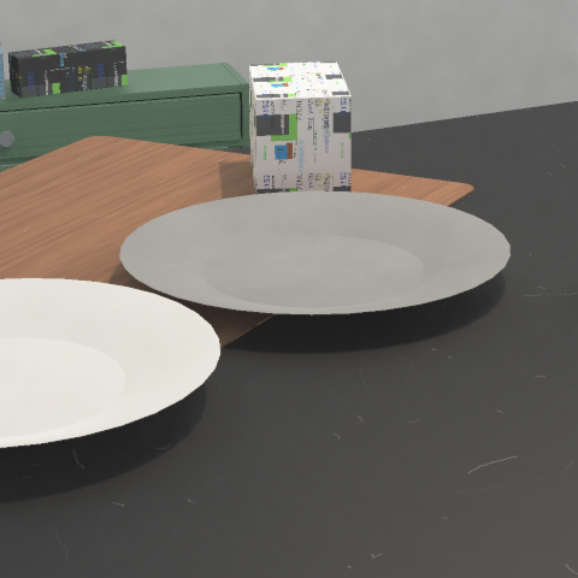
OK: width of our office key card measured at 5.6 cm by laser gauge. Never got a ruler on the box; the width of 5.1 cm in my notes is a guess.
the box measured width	6.8 cm
